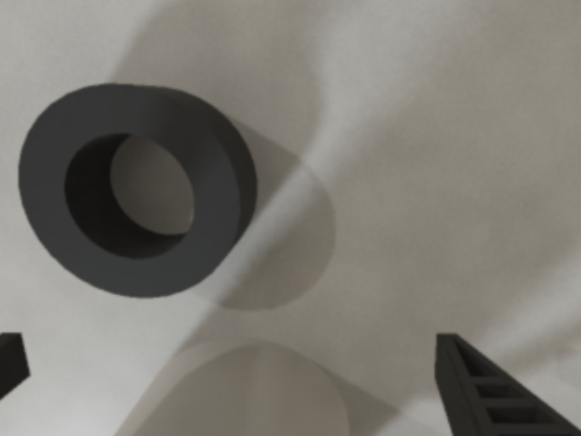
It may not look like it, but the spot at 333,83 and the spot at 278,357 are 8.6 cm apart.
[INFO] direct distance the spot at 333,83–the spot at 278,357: 8.6 cm.
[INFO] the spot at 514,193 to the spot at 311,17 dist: 7.6 cm.
